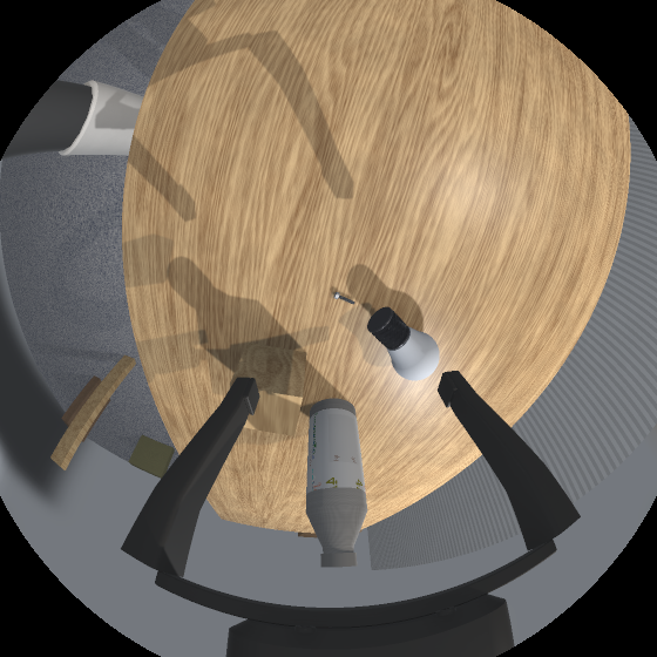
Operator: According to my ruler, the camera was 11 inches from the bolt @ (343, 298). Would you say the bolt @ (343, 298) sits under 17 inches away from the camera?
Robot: yes
